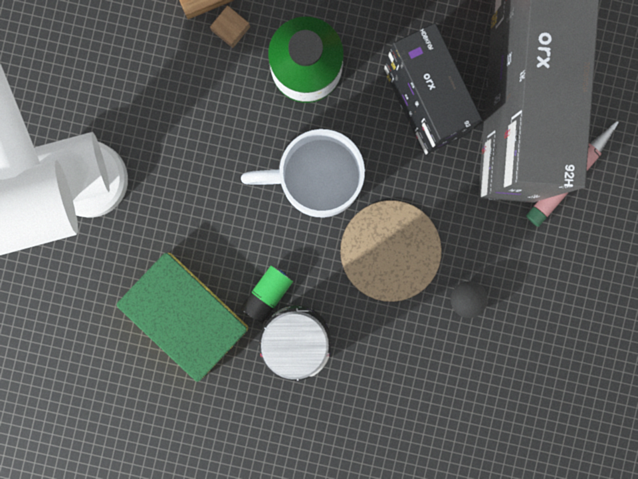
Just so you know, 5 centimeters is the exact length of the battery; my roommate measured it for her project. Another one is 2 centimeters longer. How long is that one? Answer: 7 centimeters.
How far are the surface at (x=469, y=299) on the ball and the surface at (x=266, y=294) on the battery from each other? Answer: 19 centimeters.
